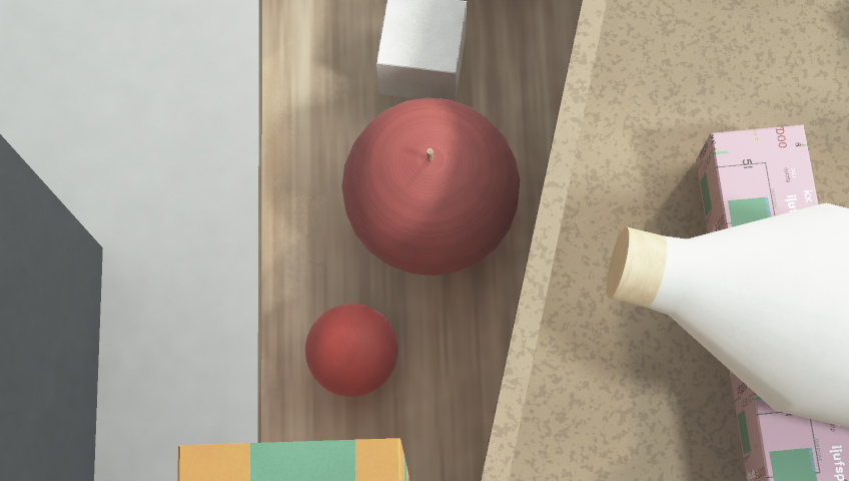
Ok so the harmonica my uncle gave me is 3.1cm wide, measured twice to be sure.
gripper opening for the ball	4.2cm
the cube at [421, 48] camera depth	62.7cm
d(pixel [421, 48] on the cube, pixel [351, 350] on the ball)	15.1cm
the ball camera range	58.2cm
